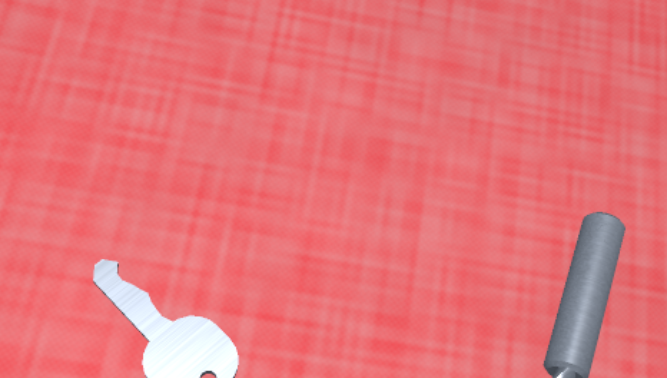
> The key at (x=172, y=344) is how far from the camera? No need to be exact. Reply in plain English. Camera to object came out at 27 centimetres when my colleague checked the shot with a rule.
That's 27 centimetres.
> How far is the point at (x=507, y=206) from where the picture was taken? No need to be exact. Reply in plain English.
It's 30 centimetres away.
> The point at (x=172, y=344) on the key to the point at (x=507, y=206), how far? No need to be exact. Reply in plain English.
It comes to 11 centimetres.
